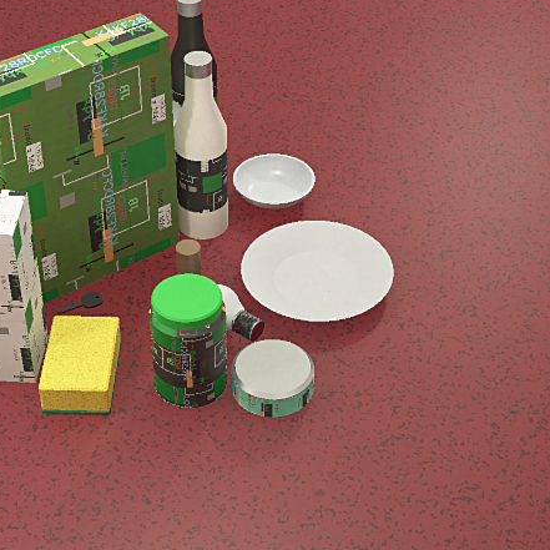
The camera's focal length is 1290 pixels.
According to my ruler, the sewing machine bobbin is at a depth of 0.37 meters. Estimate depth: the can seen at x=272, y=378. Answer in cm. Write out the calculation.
Real size ≈ 8.2 cm
Endpoints: (232, 378), (313, 378)
Apparent size = 313 - 232 = 81 px
Depth = focal length * real size / apparent size = 1290 * 8.2 / 81 = 130.6 cm
